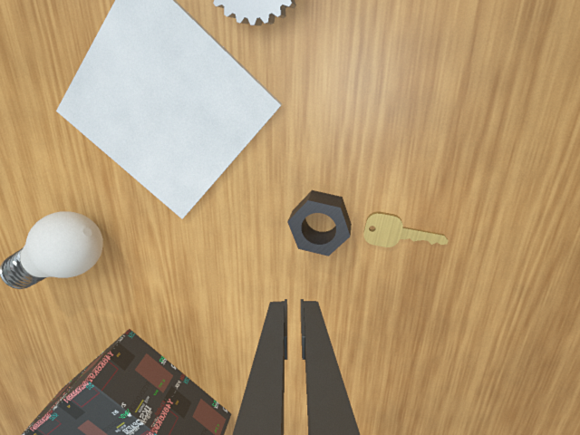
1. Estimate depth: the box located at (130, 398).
27 centimeters
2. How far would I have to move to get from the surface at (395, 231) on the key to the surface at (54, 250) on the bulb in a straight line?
20.6 centimeters
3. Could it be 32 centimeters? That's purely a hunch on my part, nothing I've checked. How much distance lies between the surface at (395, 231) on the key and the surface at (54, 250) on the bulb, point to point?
20.6 centimeters
